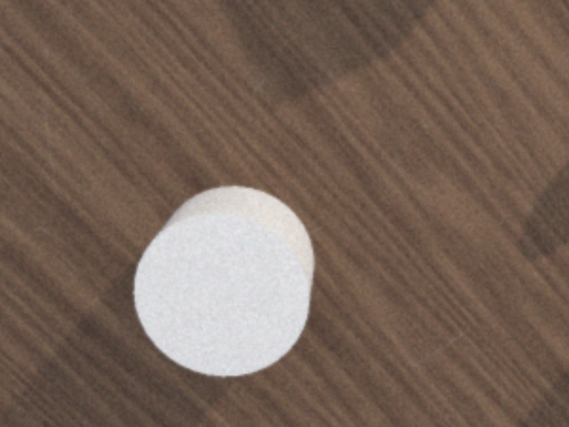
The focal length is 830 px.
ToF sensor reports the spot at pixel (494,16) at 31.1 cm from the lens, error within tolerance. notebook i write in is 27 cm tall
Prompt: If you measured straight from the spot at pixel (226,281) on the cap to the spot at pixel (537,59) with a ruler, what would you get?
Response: I get 14.3 cm.

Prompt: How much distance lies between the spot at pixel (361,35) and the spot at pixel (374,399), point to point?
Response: Straight line: 15.2 cm.

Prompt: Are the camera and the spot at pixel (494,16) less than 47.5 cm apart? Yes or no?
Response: yes

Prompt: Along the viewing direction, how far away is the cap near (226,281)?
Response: 30.2 cm.

